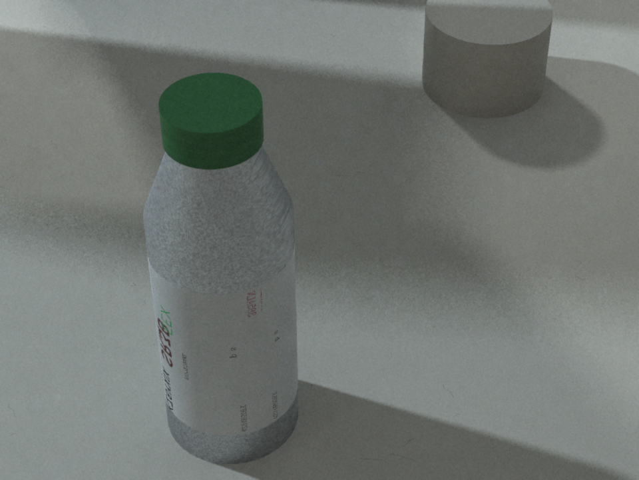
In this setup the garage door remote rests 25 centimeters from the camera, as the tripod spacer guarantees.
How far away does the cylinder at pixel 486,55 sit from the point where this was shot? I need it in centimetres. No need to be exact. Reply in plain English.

It's 58 centimeters away.

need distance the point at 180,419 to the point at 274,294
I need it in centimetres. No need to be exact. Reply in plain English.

7 centimeters

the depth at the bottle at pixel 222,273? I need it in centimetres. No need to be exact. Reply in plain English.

I'd estimate 40 centimeters.

